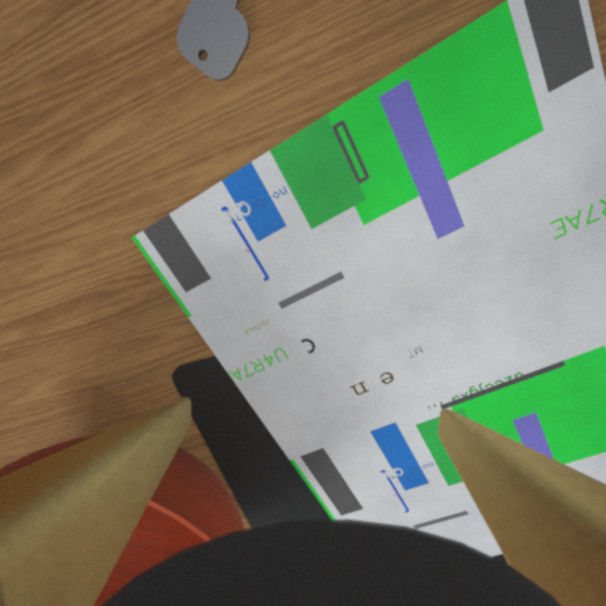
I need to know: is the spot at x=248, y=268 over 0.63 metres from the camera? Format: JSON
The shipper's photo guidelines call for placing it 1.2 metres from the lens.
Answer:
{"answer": false}
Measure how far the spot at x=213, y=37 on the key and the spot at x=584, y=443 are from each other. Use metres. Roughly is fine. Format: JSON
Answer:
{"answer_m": 0.28}
